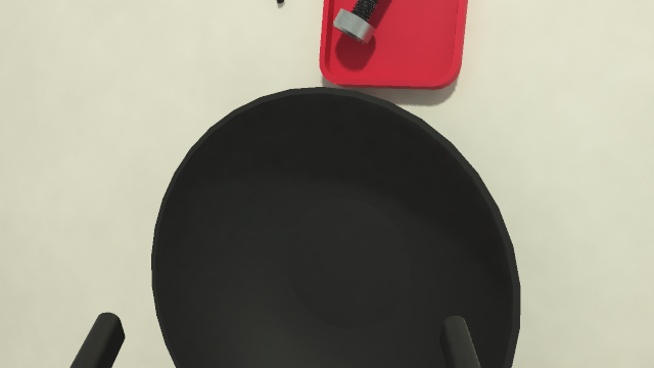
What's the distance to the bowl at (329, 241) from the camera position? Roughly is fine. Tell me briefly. It's roughly 11 inches from the lens.
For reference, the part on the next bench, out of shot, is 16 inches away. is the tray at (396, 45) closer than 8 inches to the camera no
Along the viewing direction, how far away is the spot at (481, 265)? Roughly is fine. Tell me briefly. The camera is 9 inches from the spot at (481, 265).
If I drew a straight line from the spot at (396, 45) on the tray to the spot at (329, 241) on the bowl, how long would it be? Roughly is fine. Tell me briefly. Roughly 5 inches in a straight line.
